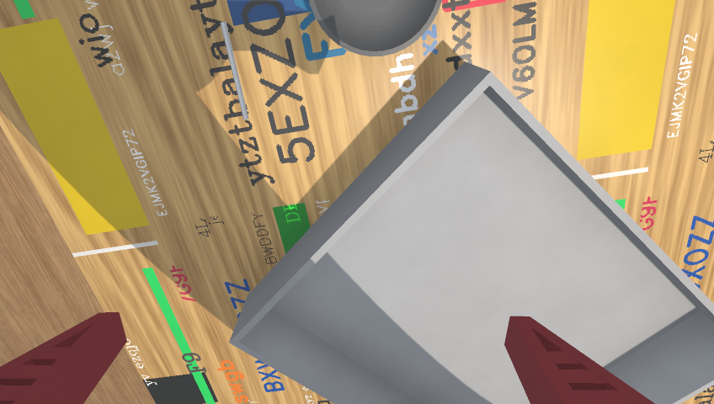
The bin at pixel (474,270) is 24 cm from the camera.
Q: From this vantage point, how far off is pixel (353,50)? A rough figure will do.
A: approx. 17 cm
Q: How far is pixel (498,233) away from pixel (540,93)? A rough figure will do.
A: approx. 8 cm
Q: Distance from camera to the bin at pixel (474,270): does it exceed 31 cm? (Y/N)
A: N
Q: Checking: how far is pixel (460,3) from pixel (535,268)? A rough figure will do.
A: approx. 16 cm
